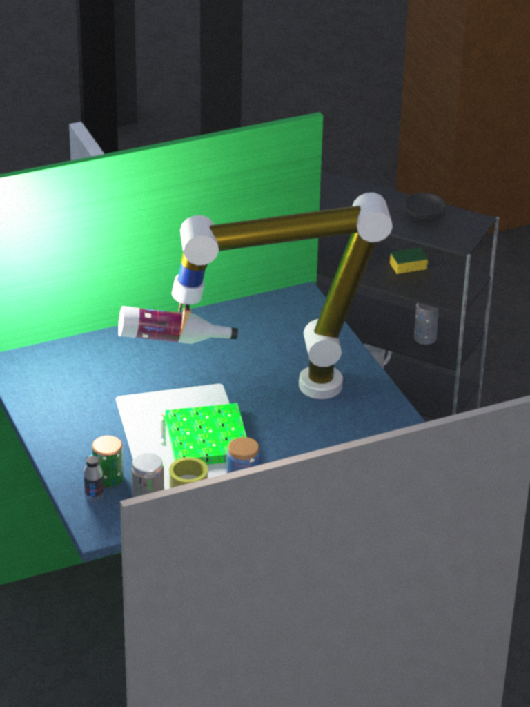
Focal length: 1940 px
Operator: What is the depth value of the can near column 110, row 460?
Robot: It's about 4.7 meters away.
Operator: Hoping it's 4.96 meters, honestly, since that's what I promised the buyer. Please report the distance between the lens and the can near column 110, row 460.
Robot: Looks like 4.7 meters.
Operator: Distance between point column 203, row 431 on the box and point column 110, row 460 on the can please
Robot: That's roughly 0.3 meters.
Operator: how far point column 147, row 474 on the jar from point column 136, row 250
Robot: 0.82 meters
